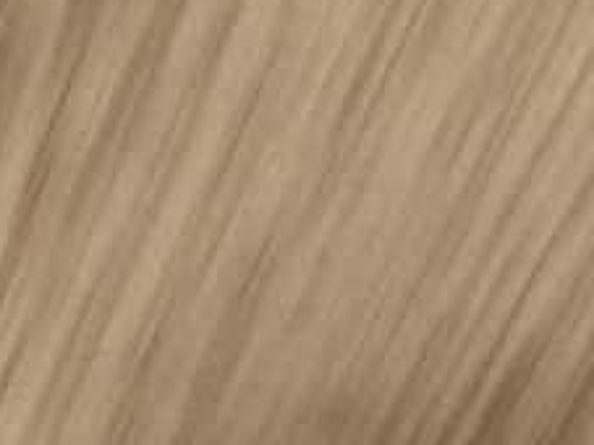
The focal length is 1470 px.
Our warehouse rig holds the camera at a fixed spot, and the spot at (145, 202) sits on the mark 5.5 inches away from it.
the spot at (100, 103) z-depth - 5.4 inches.
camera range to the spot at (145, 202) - 5.5 inches.
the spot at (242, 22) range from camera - 5.3 inches.
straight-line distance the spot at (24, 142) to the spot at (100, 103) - 0.3 inches.
